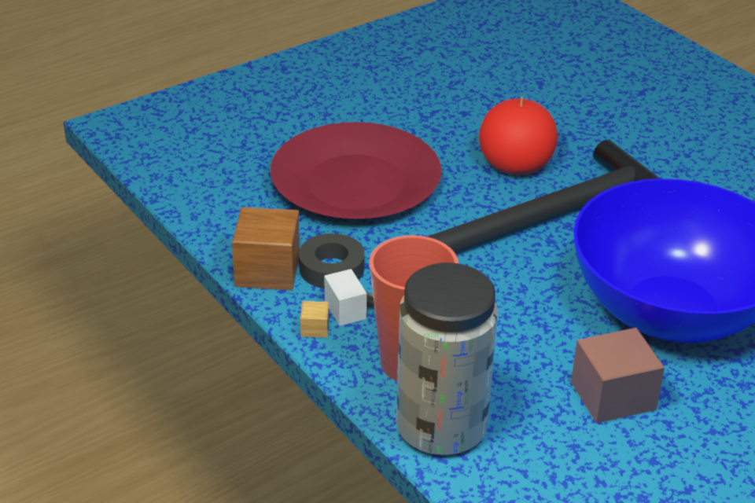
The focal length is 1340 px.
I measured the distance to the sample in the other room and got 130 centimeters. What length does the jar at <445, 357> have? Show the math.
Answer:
Depth ≈ 106.8 cm
Edge pixels: (442, 453), (450, 263)
Size in pixels = sqrt((450 - 442)^2 + (453 - 263)^2) = 190 px
True size = depth * size in pixels / focal length = 106.8 * 190 / 1340 = 15.1 cm
